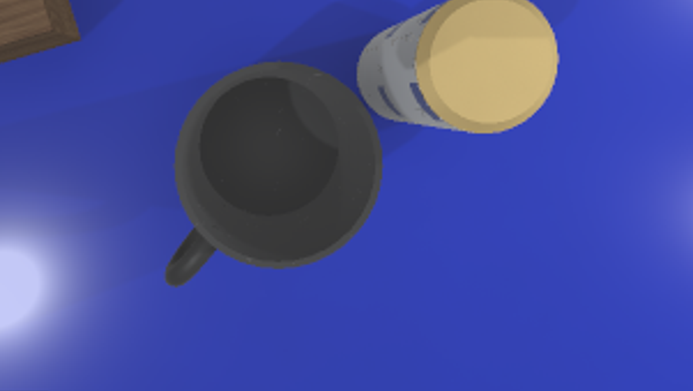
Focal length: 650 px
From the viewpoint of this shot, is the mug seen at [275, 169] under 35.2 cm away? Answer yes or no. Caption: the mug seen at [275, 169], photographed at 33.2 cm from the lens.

Yes

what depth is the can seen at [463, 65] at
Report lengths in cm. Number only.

21.9

